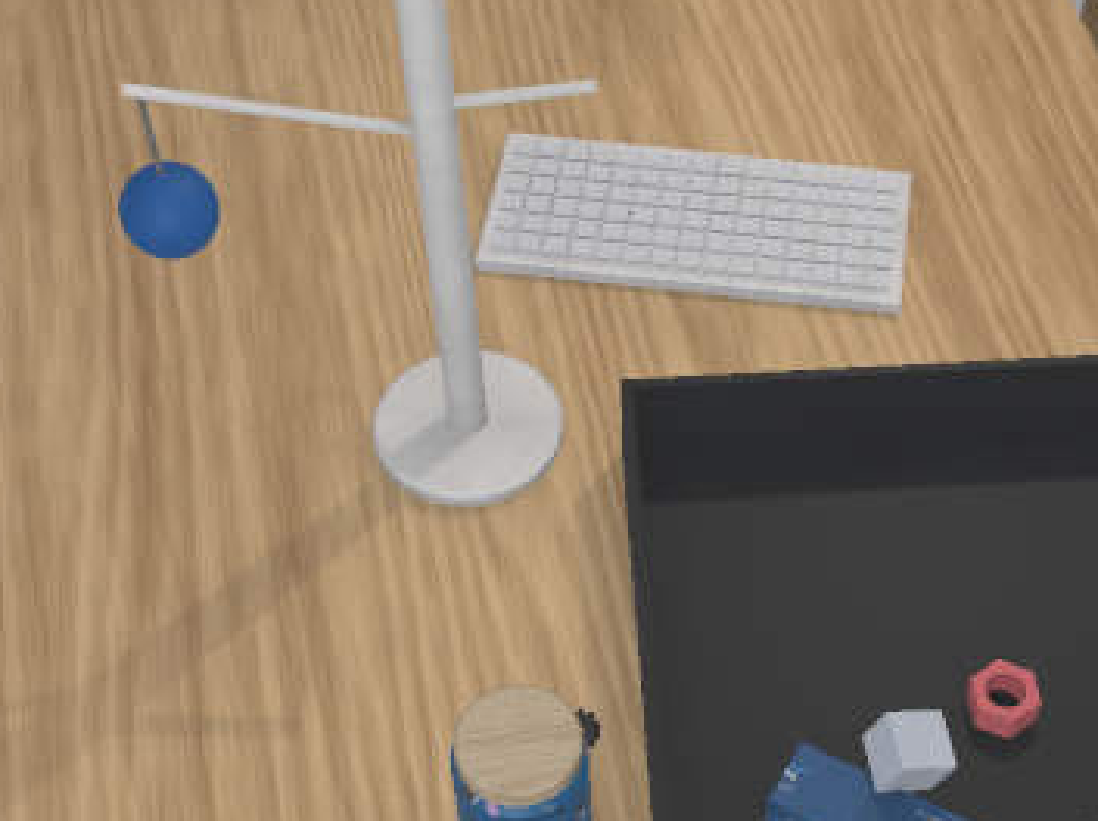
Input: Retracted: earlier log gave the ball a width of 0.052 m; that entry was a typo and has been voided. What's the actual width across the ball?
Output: 0.055 m
